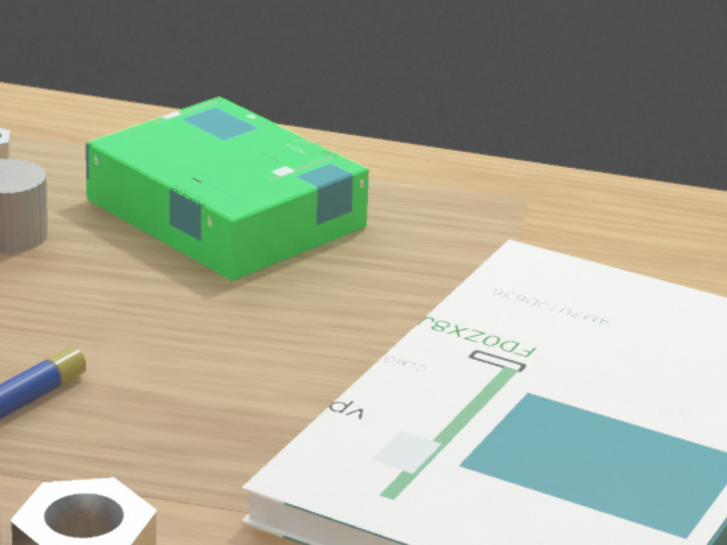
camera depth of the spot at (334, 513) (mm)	728
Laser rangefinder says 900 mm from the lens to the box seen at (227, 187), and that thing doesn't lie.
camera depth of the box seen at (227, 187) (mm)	900
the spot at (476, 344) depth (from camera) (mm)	826
